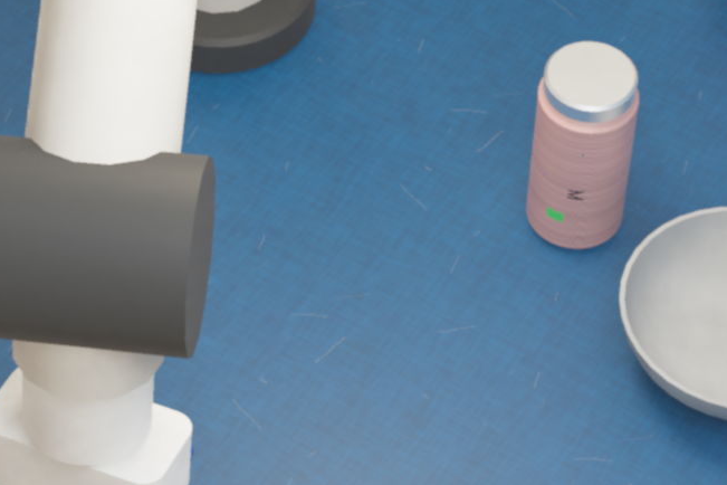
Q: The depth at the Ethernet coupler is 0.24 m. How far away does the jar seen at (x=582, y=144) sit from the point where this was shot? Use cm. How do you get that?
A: True size ≈ 6.2 cm
Opposite edges: (534, 139), (631, 150)
Size in pixels = √((631 - 534)² + (150 - 139)²) = 98 px
Focal length ≈ 2800 px
Distance = focal length × true size / size in pixels = 2800 × 6.2 / 98 = 177.1 cm
